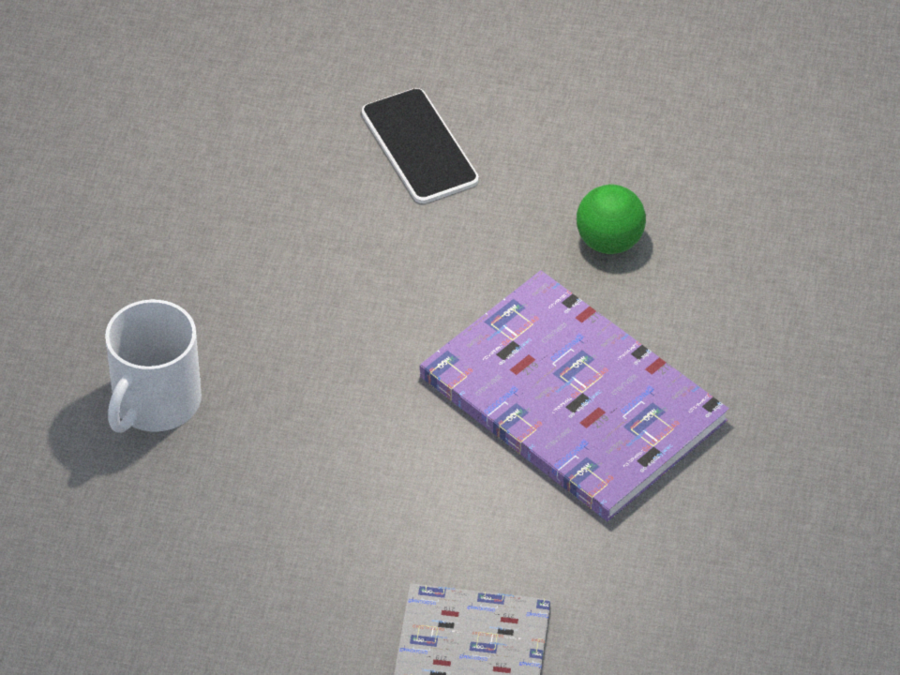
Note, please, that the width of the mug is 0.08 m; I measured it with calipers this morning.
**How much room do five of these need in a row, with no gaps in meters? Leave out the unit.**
0.4

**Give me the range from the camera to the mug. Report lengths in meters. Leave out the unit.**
2.9

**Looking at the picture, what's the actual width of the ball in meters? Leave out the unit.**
0.06

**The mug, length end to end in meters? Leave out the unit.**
0.12

